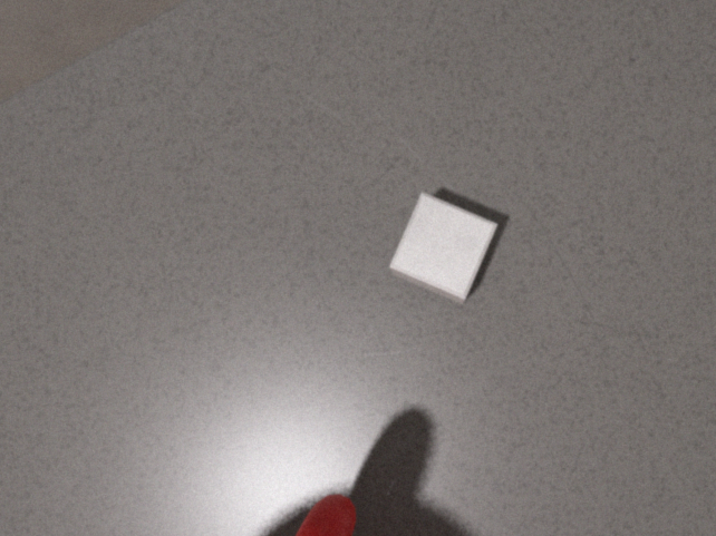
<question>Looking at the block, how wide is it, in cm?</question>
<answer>~2.3 centimetres.</answer>
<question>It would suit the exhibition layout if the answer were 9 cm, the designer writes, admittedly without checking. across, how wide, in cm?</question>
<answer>~2.3 centimetres.</answer>
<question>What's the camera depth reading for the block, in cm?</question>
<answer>~19.4 centimetres.</answer>
